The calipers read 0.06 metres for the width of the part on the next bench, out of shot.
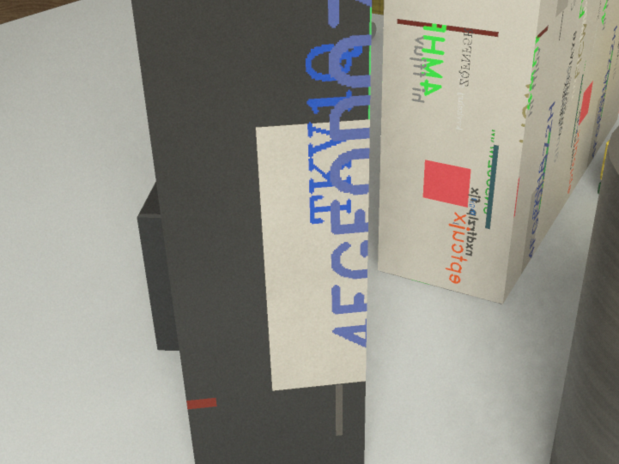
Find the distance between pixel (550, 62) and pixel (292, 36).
0.14 metres or so.
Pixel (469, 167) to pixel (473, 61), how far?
It comes to 0.04 metres.
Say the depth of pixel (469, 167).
Its depth is about 0.28 metres.
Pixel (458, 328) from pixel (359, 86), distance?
roughly 0.14 metres
